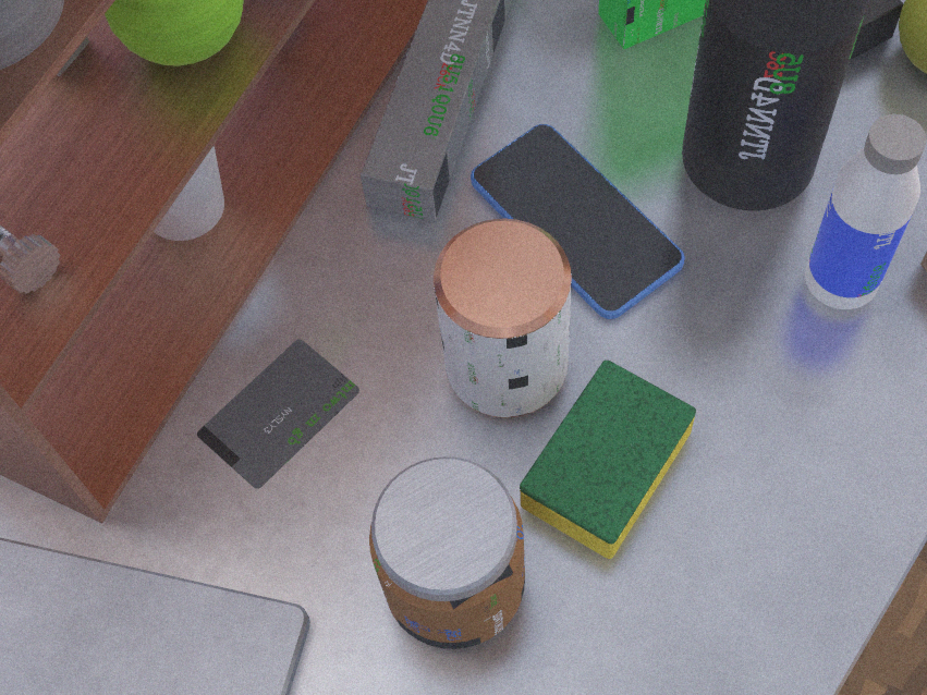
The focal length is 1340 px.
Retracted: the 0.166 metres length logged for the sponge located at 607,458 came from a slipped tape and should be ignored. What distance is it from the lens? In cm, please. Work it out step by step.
Physical size ≈ 9.9 cm
Edges: (560, 529), (652, 383)
Size in pixels = √((652 - 560)² + (529 - 383)²) = 173 px
Depth = focal length × physical size / size in pixels = 1340 × 9.9 / 173 = 76.7 cm
